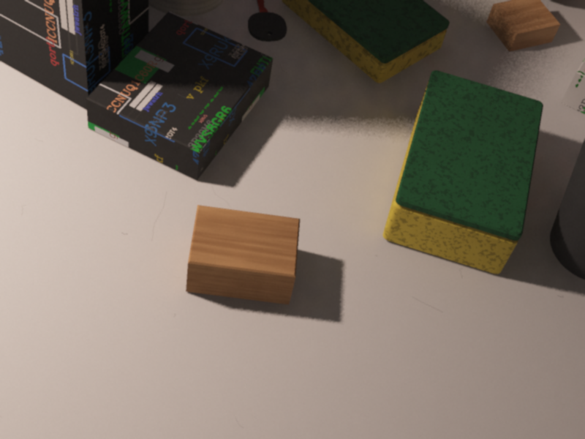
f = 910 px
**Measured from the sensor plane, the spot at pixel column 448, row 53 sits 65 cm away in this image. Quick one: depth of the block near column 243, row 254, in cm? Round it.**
49 cm.

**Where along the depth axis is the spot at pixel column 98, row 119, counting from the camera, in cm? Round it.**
55 cm.

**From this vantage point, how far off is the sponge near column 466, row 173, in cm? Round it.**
53 cm.

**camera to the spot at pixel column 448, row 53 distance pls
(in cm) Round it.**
65 cm.

